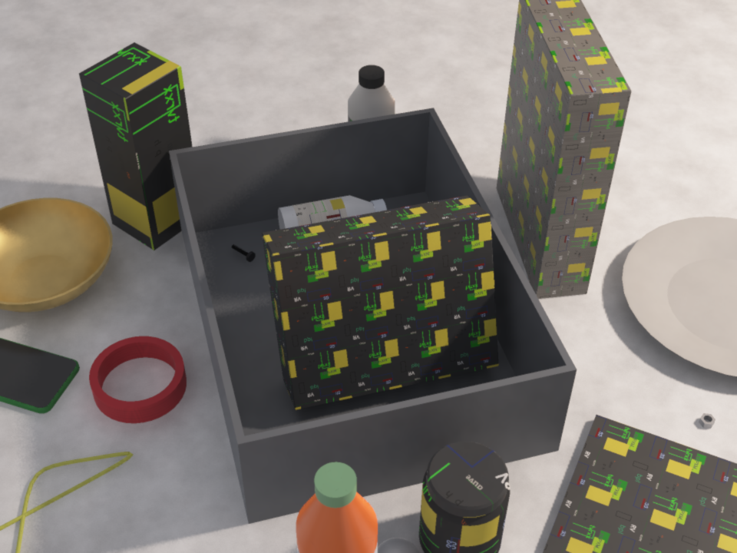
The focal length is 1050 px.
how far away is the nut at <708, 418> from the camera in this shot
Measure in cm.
102.6 cm
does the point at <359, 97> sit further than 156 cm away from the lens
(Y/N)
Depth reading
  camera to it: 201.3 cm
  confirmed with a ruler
Y
